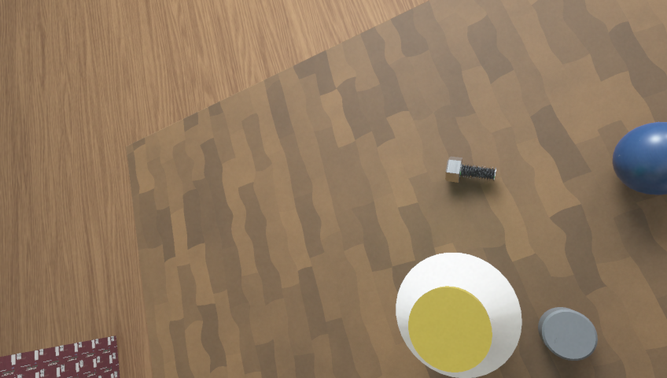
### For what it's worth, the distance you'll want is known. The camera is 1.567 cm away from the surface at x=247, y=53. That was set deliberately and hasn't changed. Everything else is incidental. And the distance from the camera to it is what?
I think there's been a mix-up: it looks like 1.567 meters, not 1.567 cm.

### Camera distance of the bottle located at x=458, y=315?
0.143 meters

